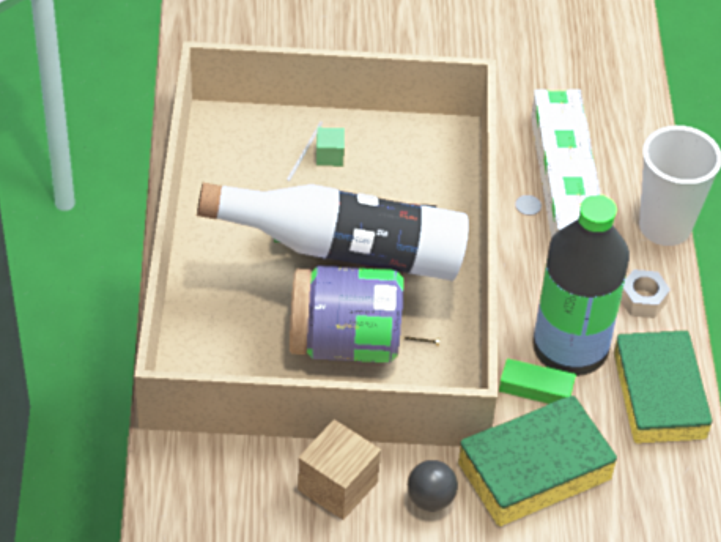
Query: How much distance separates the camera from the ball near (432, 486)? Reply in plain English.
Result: The ball near (432, 486) sits about 5ft away.
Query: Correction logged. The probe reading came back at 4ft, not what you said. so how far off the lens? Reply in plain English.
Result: 4ft from the camera.
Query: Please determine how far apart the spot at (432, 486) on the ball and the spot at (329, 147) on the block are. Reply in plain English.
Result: 1ft
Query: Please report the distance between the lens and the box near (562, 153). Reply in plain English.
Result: That's 5ft.
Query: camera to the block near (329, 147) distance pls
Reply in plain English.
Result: It's 5ft away.
